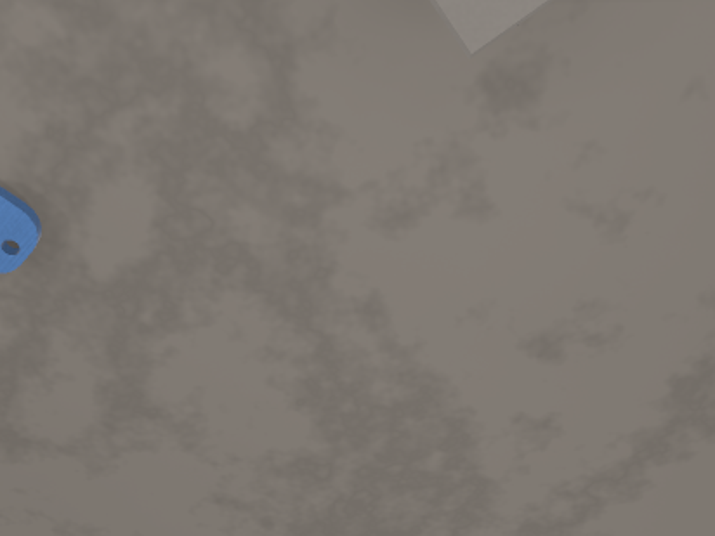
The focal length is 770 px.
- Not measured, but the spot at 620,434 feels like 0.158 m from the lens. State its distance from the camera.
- About 0.21 m.
